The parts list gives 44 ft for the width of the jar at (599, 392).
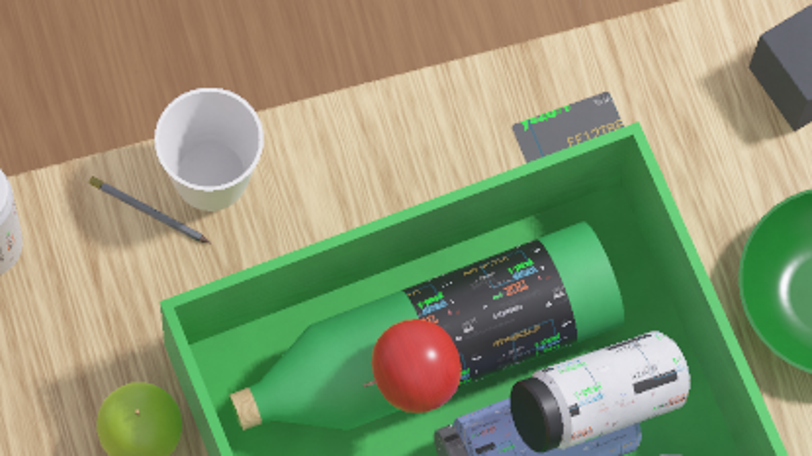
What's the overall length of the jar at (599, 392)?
Roughly 0.5 ft at its longest.

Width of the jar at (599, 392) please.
It looks closer to 0.2 ft, so I'd double-check that 44 ft.

